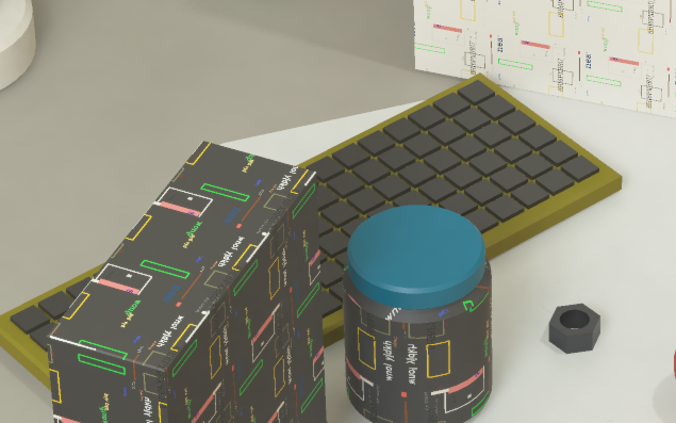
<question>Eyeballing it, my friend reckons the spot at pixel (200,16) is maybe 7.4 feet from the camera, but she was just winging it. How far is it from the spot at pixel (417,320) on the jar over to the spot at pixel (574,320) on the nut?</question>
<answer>~0.5 feet</answer>
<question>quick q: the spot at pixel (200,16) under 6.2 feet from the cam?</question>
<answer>no</answer>
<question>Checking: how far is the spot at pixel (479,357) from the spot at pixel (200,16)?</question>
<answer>~1.4 feet</answer>
